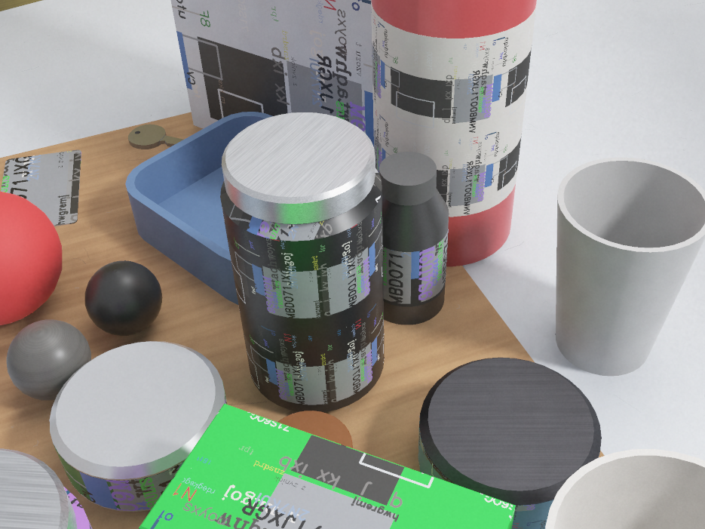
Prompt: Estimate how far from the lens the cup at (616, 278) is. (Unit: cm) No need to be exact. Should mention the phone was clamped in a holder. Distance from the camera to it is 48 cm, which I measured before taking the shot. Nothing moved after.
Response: 48 cm, as you mentioned.

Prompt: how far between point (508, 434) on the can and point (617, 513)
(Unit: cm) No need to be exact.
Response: Straight line: 7 cm.

